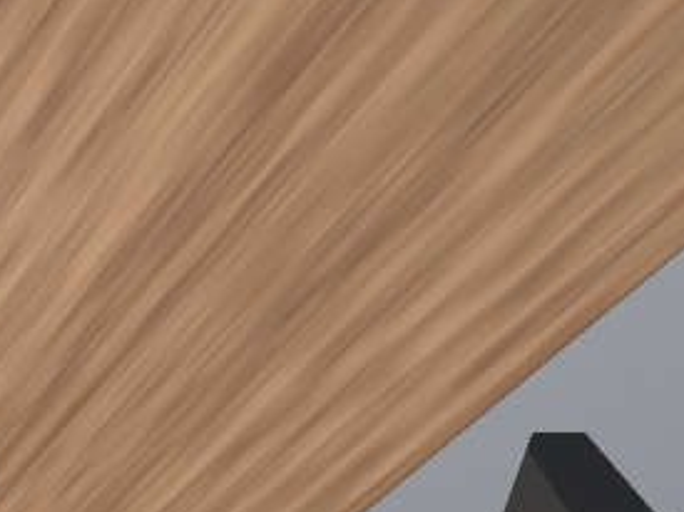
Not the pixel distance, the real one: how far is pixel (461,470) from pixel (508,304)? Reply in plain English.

Going straight from pixel (461,470) to pixel (508,304) covers 1130 mm.

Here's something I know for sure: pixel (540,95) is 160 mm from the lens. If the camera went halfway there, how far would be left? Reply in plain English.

It works out to 80 mm.

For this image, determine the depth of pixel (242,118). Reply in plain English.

The depth of pixel (242,118) is 153 mm.

